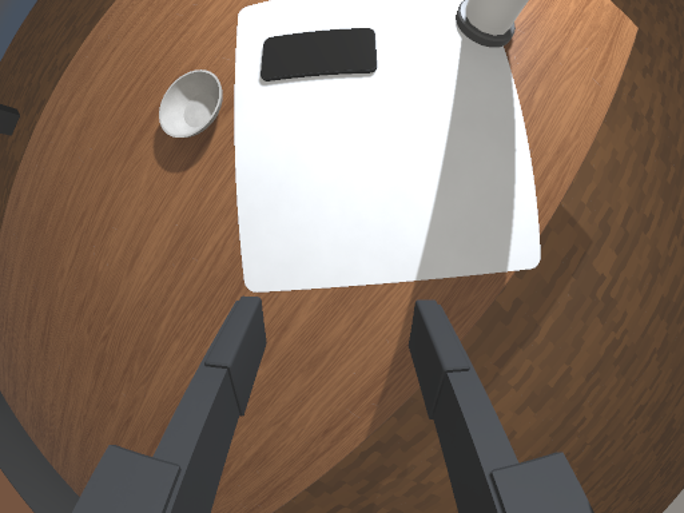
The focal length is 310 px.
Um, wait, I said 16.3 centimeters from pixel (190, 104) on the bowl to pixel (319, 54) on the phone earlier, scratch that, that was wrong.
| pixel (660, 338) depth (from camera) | 108 centimeters. |
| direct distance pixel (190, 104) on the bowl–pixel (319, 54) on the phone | 20.1 centimeters. |
